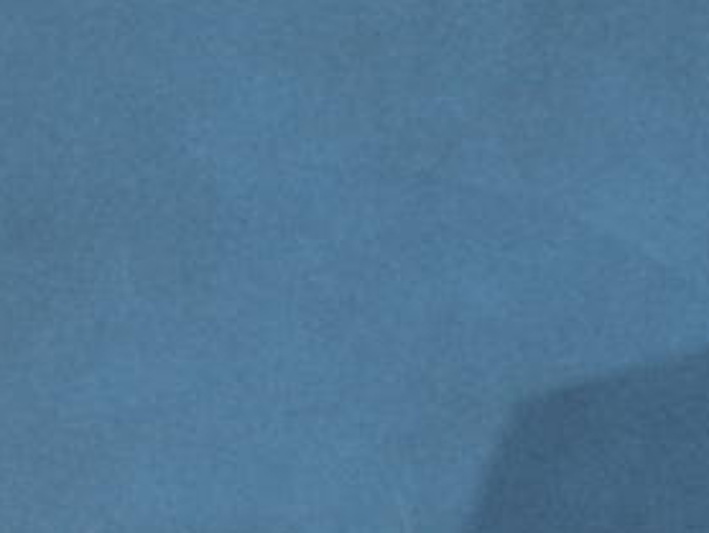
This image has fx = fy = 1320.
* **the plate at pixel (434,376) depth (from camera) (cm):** 16.1
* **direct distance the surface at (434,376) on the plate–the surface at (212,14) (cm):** 5
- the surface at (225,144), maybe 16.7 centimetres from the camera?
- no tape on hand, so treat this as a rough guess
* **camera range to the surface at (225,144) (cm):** 16.3
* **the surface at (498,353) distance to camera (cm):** 16.1
